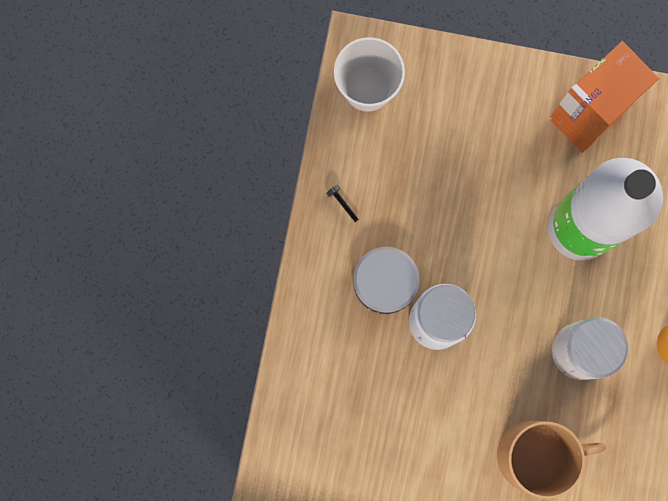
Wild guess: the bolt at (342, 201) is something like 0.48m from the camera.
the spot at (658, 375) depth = 1.51m
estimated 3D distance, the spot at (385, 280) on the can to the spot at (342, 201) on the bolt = 0.12m
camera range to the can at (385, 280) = 1.5m
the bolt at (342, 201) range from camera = 1.53m
